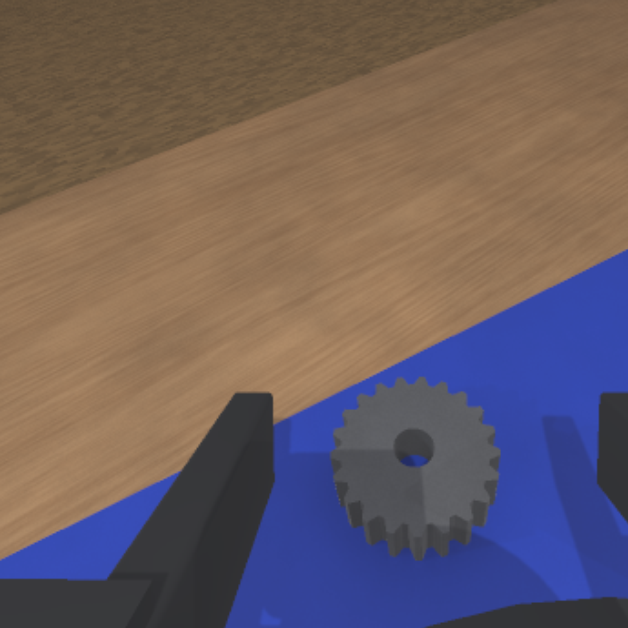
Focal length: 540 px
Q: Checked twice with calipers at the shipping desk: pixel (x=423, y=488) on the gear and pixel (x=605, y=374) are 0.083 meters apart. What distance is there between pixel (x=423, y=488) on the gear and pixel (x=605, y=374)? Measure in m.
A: 0.083
